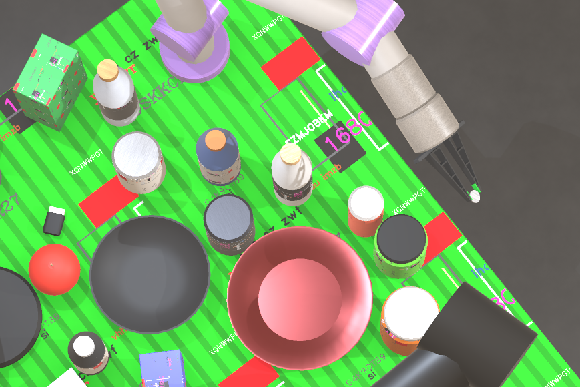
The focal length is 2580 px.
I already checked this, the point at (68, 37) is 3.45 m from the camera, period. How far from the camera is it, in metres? 3.45
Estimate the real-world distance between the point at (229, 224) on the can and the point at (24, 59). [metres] 0.7
